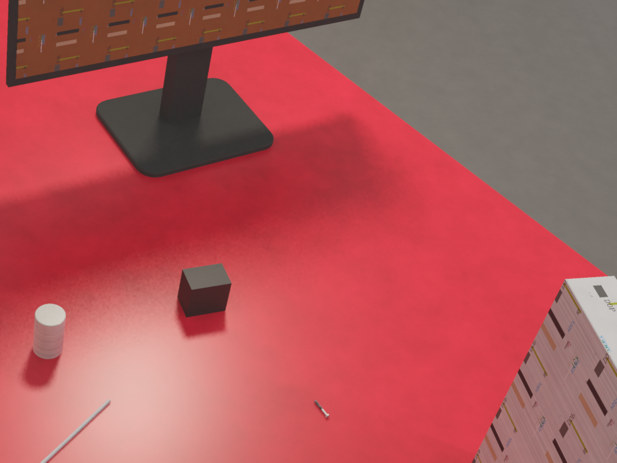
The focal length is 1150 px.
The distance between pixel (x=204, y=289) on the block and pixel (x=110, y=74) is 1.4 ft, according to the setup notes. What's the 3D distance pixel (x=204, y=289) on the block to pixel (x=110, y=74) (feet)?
1.4 ft
